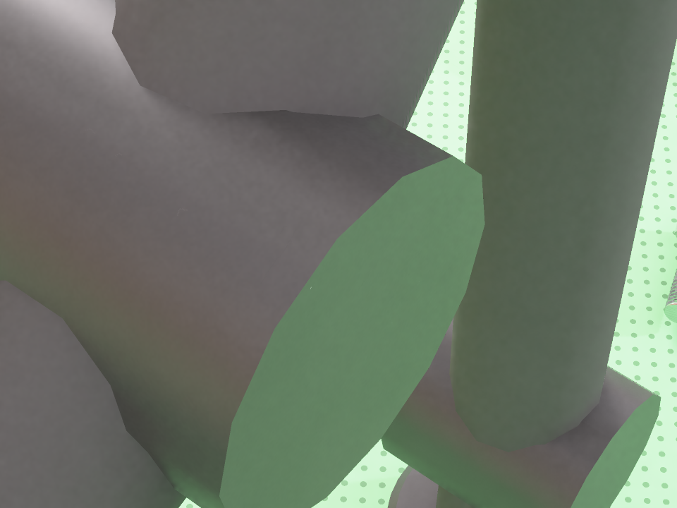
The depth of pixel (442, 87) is 0.938 metres.
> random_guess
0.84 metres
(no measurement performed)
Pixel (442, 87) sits 0.938 metres from the camera.
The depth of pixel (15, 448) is 0.27 metres.
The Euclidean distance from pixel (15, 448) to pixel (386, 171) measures 0.078 metres.
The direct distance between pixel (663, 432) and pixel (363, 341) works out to 0.527 metres.
